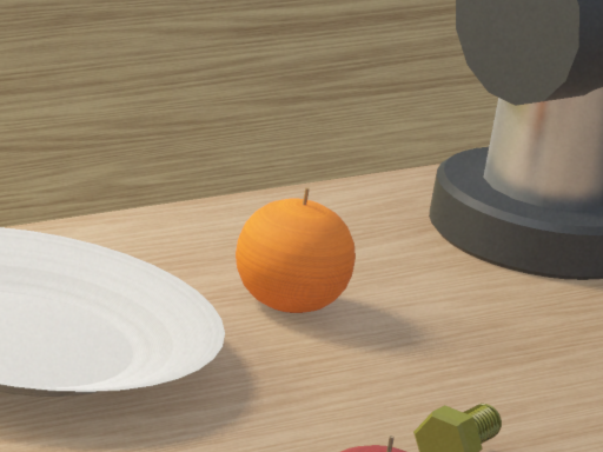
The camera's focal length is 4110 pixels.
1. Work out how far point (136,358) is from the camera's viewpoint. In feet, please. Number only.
7.4
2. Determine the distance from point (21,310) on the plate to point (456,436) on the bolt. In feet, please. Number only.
0.9
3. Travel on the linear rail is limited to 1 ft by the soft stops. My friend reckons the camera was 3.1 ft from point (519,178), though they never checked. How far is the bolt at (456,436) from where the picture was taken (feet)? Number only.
7.1
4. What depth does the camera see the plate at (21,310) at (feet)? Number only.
7.5
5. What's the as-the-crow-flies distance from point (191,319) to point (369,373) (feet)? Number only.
0.3
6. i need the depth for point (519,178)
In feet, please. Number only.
8.2
